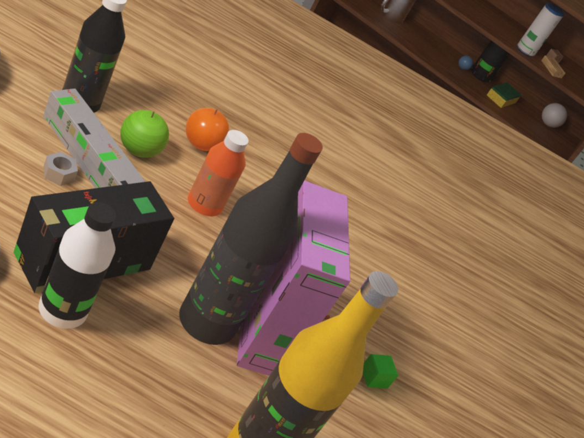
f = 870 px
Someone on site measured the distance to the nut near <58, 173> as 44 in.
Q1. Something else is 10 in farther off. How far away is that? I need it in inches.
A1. 54 in

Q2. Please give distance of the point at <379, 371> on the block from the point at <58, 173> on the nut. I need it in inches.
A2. 19 in

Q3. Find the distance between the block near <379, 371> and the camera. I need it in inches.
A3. 43 in

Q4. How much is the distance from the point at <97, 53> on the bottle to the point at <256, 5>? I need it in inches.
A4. 23.1 in

